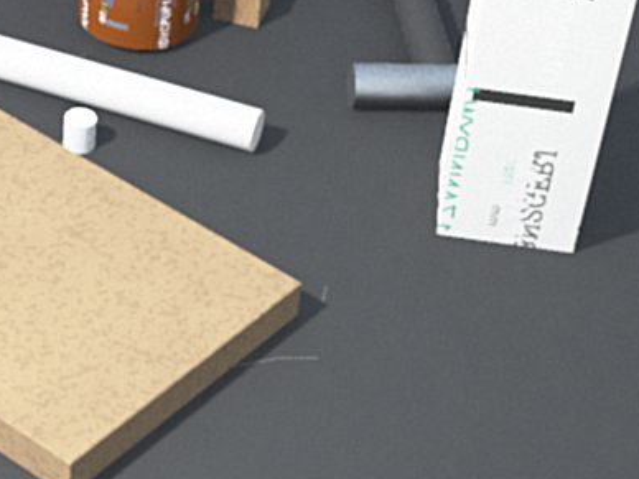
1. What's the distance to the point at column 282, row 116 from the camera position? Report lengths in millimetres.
1289
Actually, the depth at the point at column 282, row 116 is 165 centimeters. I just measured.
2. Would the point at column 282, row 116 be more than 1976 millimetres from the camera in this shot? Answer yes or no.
No.
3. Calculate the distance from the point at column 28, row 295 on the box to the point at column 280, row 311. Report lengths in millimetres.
169
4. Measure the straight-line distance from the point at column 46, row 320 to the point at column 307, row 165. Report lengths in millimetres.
290
